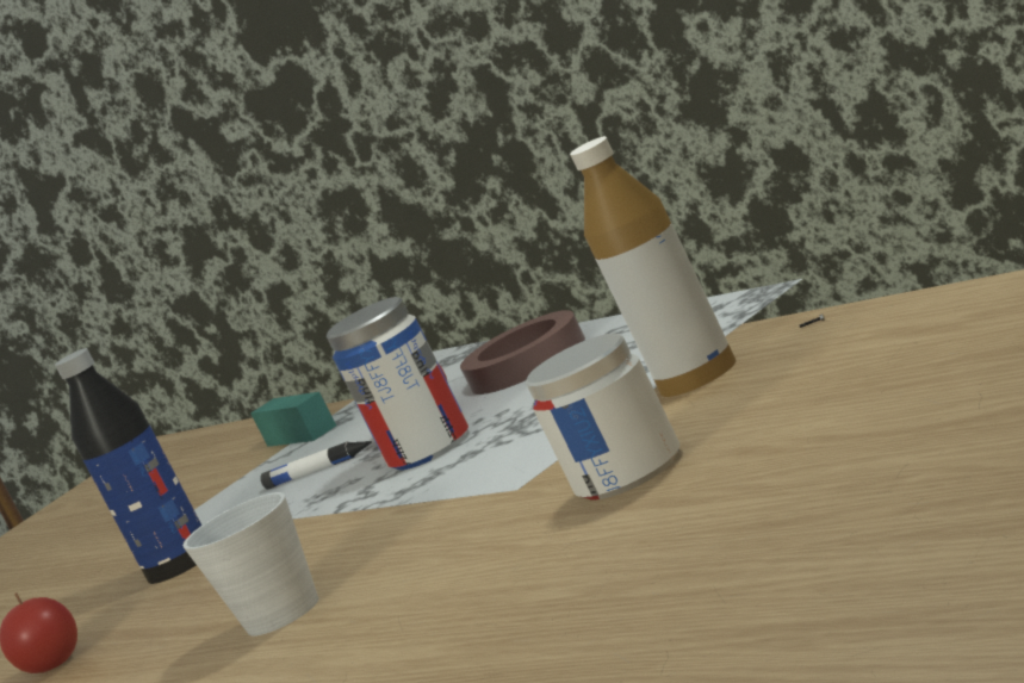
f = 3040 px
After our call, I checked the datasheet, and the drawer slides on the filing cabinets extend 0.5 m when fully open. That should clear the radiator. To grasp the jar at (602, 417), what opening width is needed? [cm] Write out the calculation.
Depth ≈ 215.2 cm
Endpoints: (550, 442), (654, 392)
Span in the image = √((654 - 550)² + (442 - 392)²) = 115 px
Real span = depth × span in the image / focal length = 215.2 × 115 / 3040 = 8.1 cm
